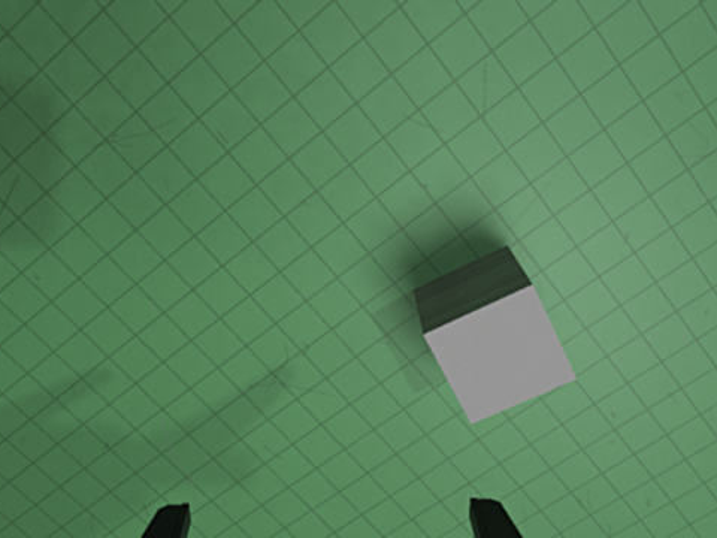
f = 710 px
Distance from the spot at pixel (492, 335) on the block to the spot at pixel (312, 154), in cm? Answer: 7.2
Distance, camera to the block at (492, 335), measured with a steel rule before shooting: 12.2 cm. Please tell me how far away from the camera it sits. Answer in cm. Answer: 12.2
